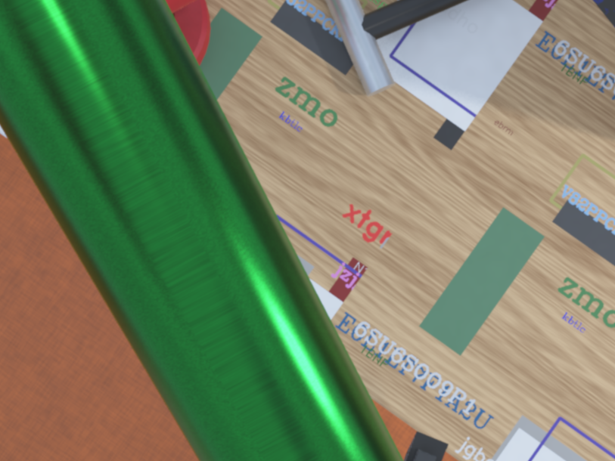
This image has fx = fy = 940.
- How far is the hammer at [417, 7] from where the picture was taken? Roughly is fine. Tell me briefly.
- About 82cm.
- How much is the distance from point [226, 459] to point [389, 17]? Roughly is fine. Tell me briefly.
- Estimated: 54cm.
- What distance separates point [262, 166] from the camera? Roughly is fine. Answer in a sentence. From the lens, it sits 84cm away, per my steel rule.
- I'll go with the given 84cm.
